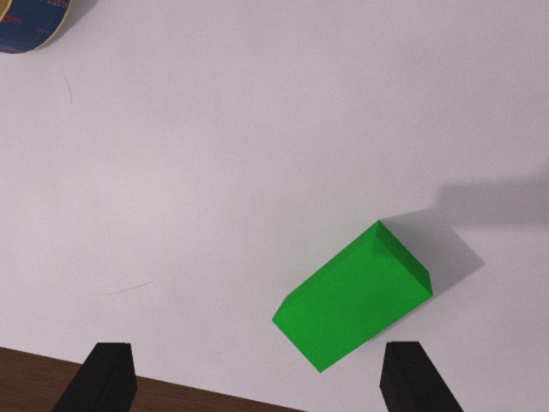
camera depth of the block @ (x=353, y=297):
14.2 centimetres
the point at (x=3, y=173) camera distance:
21.3 centimetres
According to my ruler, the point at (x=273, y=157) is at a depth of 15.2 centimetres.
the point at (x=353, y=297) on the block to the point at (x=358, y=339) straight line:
1.6 centimetres
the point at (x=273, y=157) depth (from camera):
15.2 centimetres
